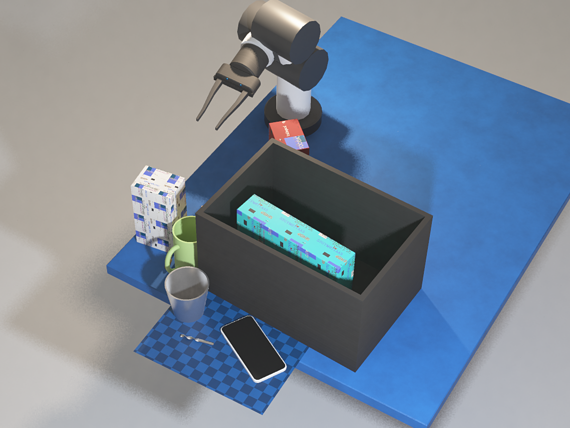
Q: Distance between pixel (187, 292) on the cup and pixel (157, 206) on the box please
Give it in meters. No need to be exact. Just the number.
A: 0.2
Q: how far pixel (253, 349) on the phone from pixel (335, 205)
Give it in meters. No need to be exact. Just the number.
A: 0.3
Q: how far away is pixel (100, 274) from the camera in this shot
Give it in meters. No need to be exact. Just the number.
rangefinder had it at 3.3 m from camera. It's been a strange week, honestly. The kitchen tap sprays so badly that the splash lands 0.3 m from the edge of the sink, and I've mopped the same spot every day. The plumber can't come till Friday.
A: 3.3
